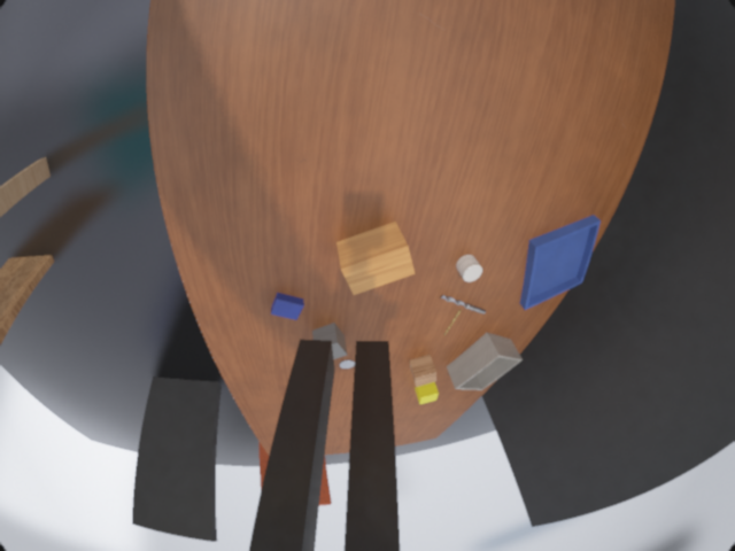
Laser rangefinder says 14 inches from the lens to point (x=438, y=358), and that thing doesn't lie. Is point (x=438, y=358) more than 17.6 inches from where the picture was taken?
no
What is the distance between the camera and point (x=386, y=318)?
11 inches
